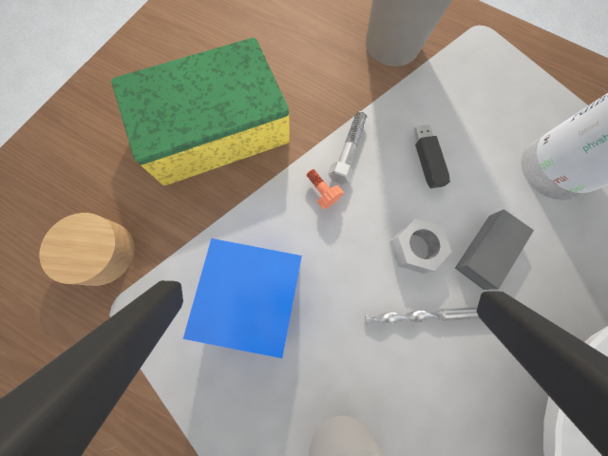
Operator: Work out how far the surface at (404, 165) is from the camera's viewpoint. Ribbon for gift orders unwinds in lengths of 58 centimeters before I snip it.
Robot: about 21.8 centimeters
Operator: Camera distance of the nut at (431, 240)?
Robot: about 19.5 centimeters
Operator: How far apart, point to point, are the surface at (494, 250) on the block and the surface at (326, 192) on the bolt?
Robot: about 12.1 centimeters
